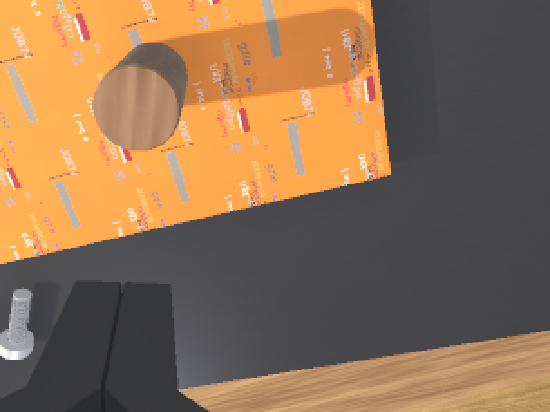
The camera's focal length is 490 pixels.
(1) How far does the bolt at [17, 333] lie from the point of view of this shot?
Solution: 307 mm or so.
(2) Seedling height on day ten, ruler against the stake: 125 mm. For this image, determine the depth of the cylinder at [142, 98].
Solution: The cylinder at [142, 98] sits about 179 mm away.
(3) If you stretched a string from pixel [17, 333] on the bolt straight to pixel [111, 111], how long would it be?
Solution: They're about 207 mm apart.
